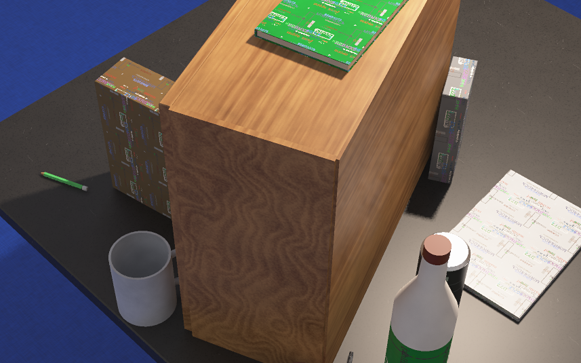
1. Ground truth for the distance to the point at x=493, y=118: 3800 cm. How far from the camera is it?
3800 cm can't be right. It looks like about 166.6 cm.
